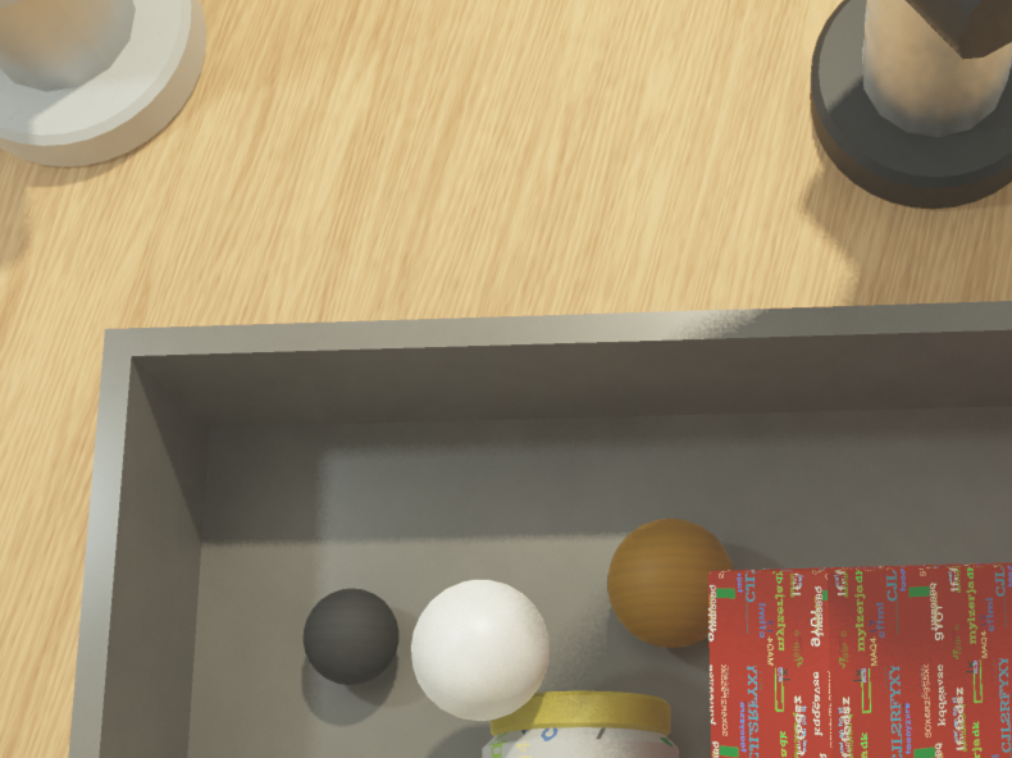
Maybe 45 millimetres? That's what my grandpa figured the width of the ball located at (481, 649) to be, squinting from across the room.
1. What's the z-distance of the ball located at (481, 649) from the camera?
Along the camera's viewing axis, the ball located at (481, 649) is 772 millimetres out.
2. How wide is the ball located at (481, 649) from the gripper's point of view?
For the ball located at (481, 649), the width is 55 millimetres.
